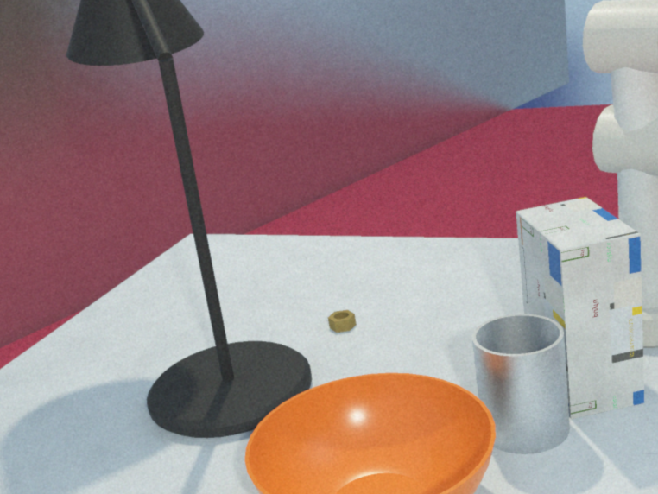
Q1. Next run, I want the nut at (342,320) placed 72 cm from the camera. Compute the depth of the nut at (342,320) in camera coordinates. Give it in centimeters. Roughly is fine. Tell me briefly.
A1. Around 96 cm.

